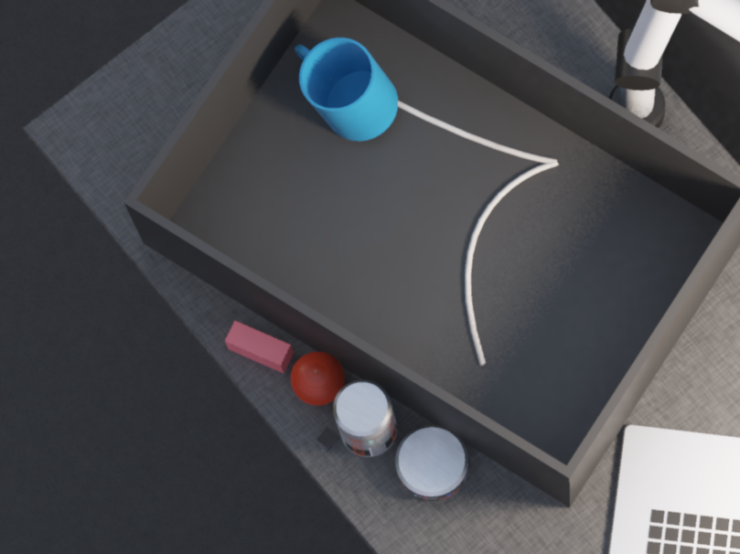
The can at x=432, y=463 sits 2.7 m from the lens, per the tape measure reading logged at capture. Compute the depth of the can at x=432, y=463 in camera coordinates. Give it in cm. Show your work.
Depth = 270.0 cm (your figure)
So the depth is 270.0 cm.
